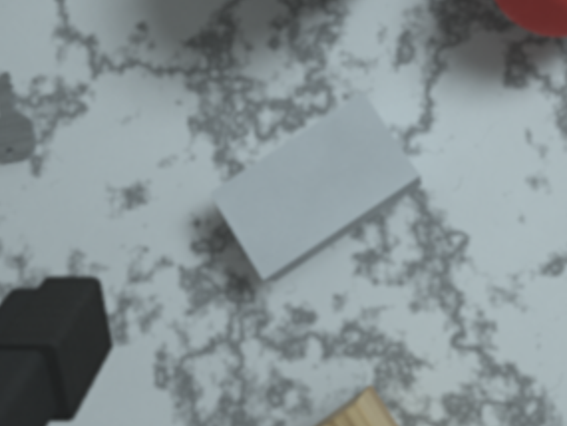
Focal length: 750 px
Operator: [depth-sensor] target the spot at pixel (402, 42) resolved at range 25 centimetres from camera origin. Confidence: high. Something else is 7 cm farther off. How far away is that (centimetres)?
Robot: 32 cm
